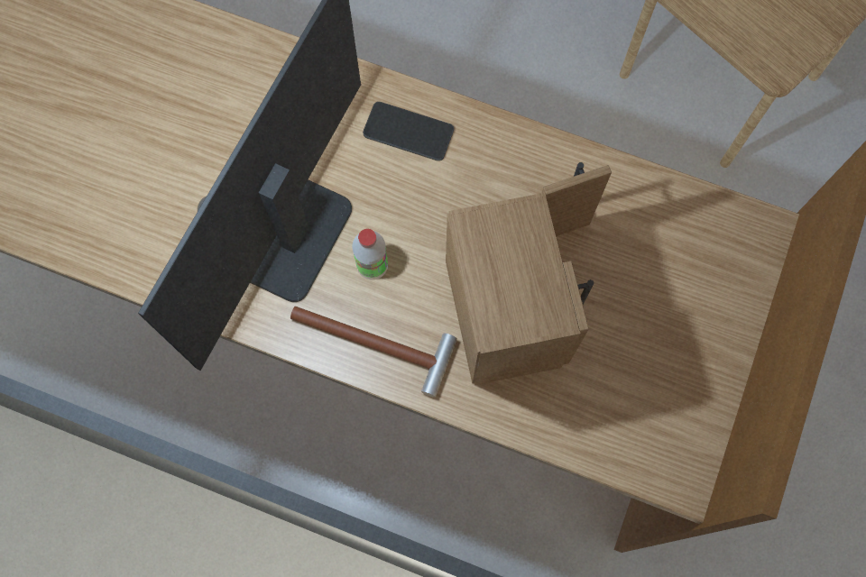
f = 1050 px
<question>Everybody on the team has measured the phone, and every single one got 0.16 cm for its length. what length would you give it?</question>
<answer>About 0.16m, going by the photo. Is 0.16 cm a typo?</answer>
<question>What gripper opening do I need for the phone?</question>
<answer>Something like 0.07m.</answer>
